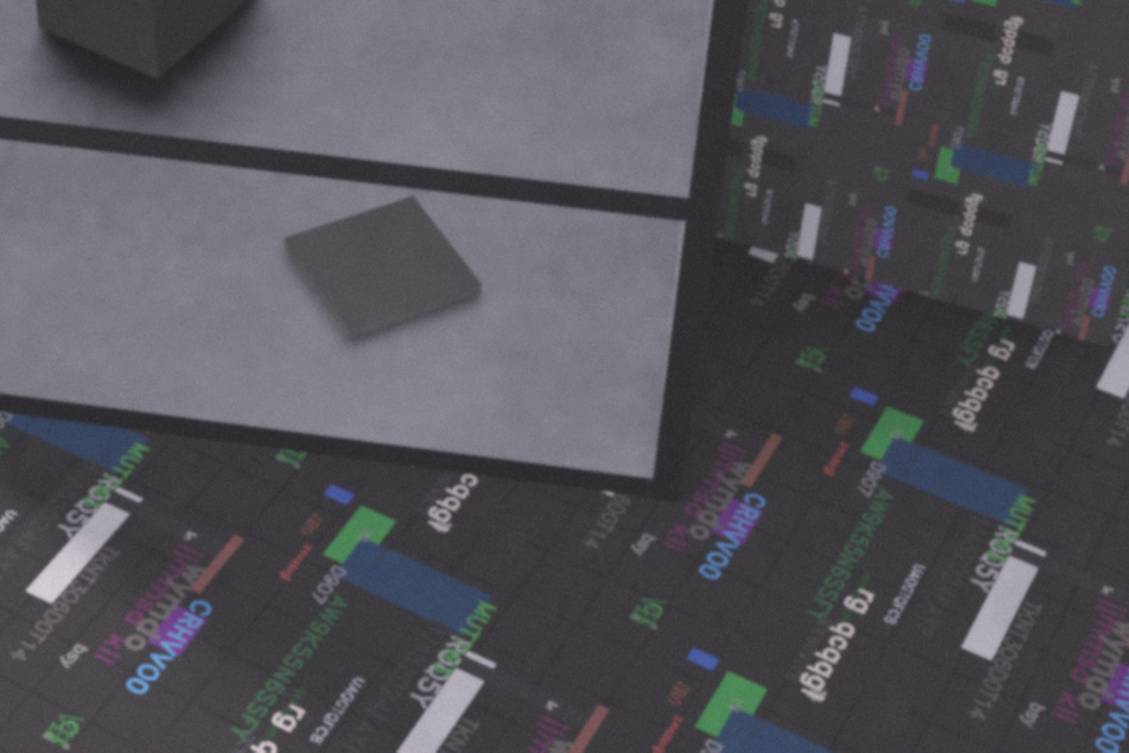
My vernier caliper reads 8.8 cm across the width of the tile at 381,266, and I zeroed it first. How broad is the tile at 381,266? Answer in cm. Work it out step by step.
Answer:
Real size: about 8.8 cm (from the question)
No estimate is needed, so the answer is 8.8 cm.
